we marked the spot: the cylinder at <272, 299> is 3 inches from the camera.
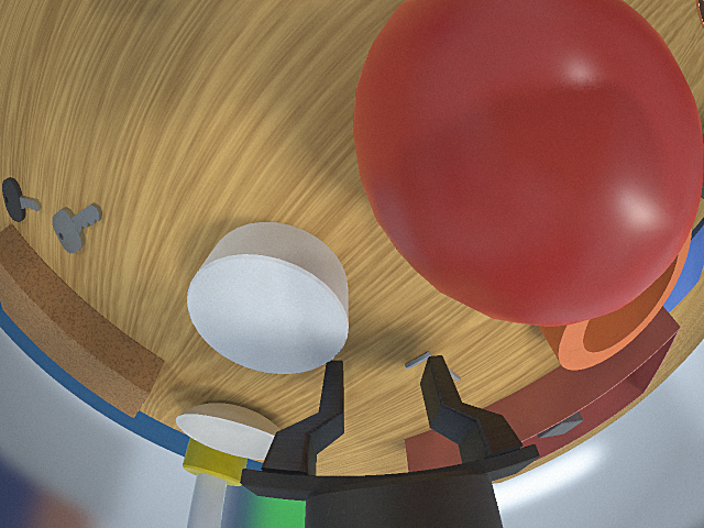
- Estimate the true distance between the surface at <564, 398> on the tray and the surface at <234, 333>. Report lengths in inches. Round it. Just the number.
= 8
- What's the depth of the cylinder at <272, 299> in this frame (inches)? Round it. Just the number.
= 3
